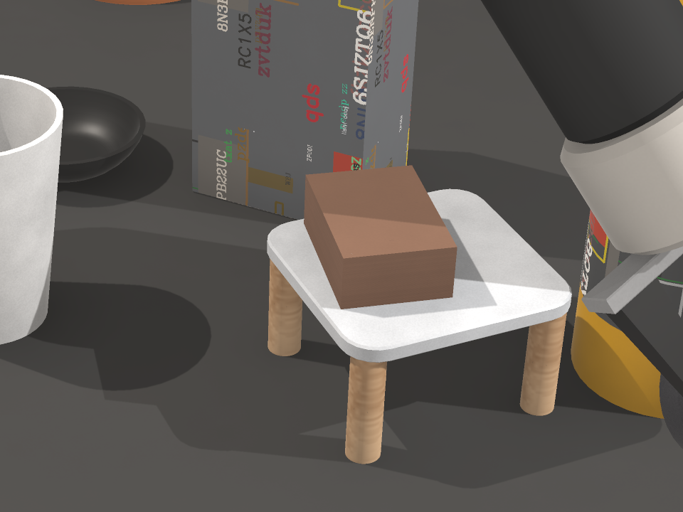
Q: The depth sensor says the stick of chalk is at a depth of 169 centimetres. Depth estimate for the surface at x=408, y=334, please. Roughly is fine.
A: ~73 centimetres
